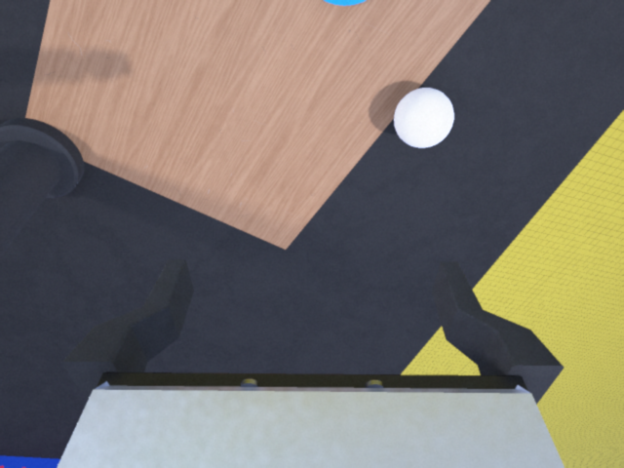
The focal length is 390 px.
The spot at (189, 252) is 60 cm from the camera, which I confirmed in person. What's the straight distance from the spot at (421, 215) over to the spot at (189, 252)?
35.4 cm
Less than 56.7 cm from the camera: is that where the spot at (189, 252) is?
no
